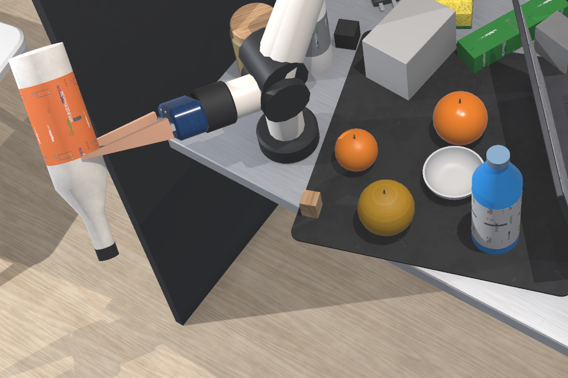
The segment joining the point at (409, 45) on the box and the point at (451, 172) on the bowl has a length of 0.7 feet.
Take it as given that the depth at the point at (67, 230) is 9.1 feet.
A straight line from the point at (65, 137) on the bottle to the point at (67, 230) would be 4 feet long.
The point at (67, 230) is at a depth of 9.1 feet.
